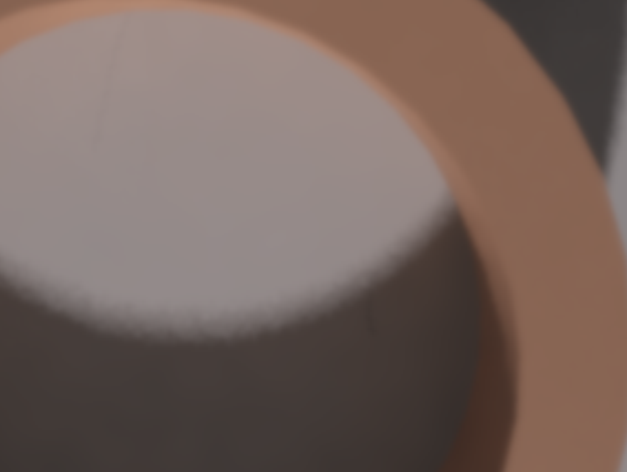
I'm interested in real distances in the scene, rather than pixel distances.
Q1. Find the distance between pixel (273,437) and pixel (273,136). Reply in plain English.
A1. About 3.7 cm, straight-line.

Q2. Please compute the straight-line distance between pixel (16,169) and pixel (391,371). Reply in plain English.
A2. About 5.1 cm.

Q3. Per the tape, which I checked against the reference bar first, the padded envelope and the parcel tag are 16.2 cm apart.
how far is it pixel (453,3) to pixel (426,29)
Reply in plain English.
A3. approx 0.3 cm

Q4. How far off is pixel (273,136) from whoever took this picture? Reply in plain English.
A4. That's 13.3 cm.

